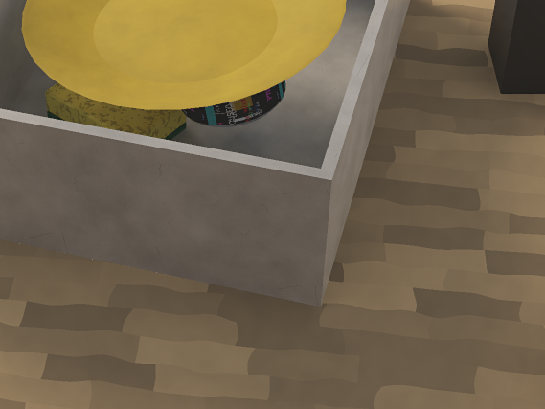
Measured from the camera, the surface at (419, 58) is 1188 mm away.
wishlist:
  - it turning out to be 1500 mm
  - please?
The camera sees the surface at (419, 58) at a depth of 1188 mm.
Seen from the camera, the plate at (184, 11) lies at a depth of 1066 mm.
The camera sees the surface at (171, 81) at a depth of 1006 mm.
